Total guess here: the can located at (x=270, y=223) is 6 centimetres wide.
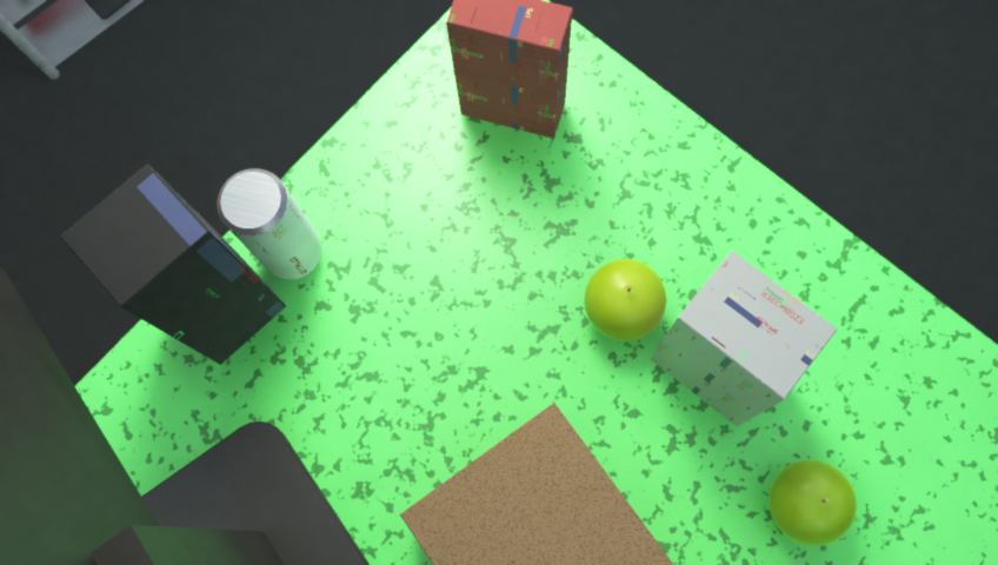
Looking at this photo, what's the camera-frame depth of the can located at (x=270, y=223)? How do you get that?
Physical span ≈ 5.2 cm
Edge pixels: (246, 247), (295, 201)
Span in the image = √((295 − 246)² + (247 − 201)²) = 67 px
Focal length ≈ 980 px
Distance from the camera = focal length × physical span / span in the image = 980 × 5.2 / 67 = 76.1 cm
